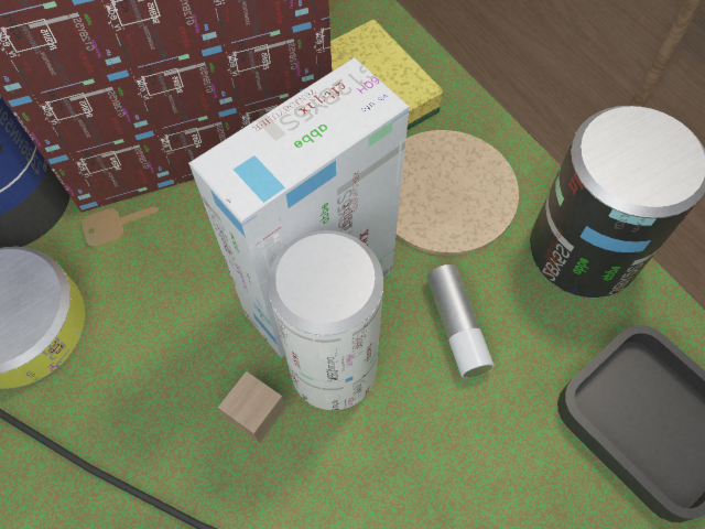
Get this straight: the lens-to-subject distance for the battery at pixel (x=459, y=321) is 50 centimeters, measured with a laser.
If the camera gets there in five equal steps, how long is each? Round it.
10 centimeters.
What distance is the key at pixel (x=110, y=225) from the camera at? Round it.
56 centimeters.
